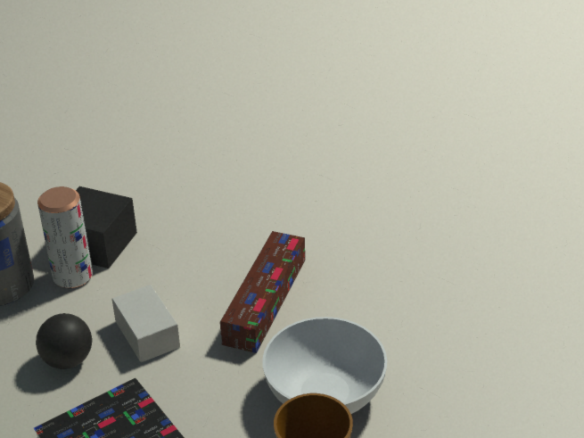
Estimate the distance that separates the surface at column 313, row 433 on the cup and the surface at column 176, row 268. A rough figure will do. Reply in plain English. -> Straight-line distance, the surface at column 313, row 433 on the cup to the surface at column 176, row 268: 38 centimeters.
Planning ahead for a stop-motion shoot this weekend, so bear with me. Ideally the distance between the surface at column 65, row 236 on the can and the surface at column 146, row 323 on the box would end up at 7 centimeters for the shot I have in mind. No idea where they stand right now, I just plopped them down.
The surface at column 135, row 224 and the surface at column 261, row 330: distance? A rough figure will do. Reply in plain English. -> Straight-line distance, the surface at column 135, row 224 to the surface at column 261, row 330: 29 centimeters.
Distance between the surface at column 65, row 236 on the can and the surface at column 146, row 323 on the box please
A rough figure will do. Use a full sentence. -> The vector from the surface at column 65, row 236 on the can to the surface at column 146, row 323 on the box has a length of 16 centimeters.
